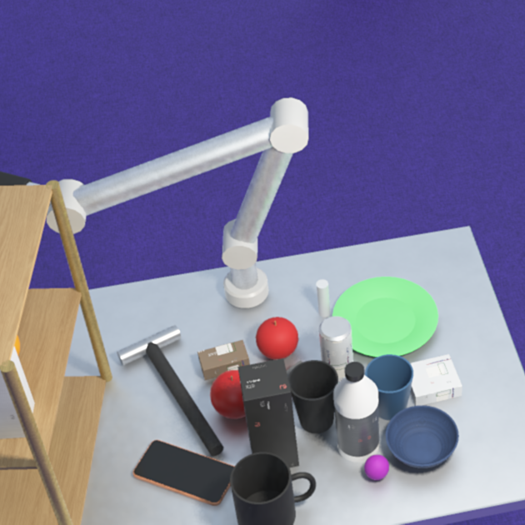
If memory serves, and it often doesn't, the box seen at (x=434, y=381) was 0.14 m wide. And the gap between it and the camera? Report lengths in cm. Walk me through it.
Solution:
Real span ≈ 7.7 cm
Edge pixels: (412, 385), (456, 374)
Span in the image = √((456 - 412)² + (385 - 374)²) = 45 px
Focal length ≈ 1250 px
Depth = focal length × real span / span in the image = 1250 × 7.7 / 45 = 213.9 cm
